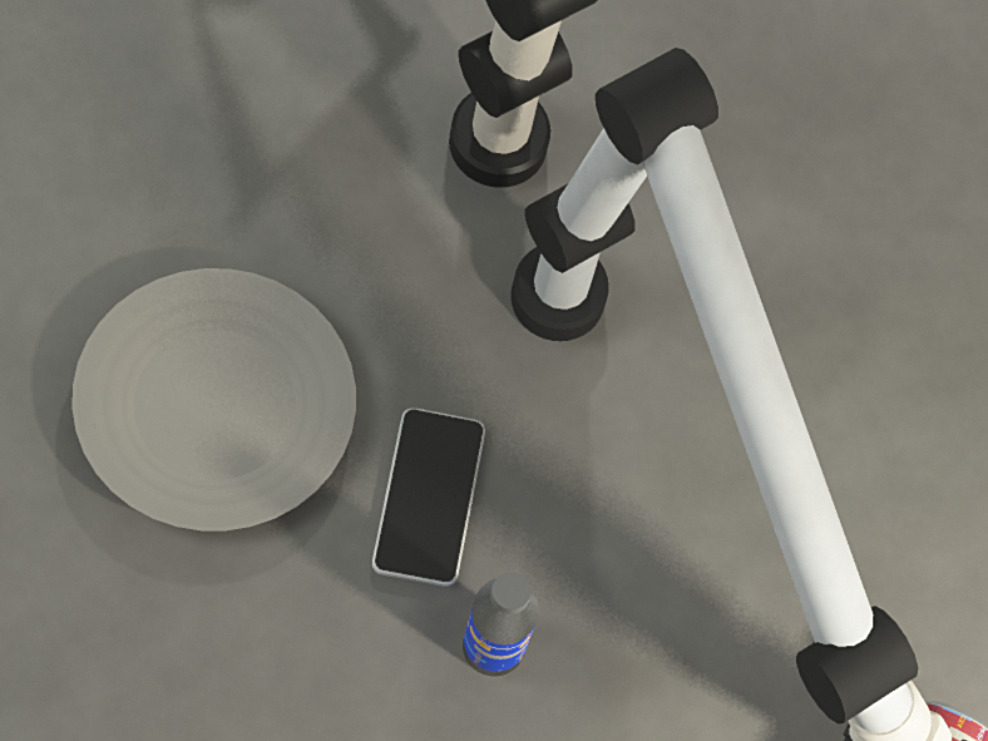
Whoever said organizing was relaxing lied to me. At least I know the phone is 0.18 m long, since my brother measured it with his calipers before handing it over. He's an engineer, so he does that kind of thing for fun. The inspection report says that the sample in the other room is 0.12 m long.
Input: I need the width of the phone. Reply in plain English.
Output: The width of the phone is 0.09 m.
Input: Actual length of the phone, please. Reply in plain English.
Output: Along its longest axis, the phone measures 0.18 m.
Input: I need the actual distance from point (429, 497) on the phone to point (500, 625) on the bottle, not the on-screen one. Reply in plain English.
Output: The 3D distance between point (429, 497) on the phone and point (500, 625) on the bottle comes to 0.23 m.
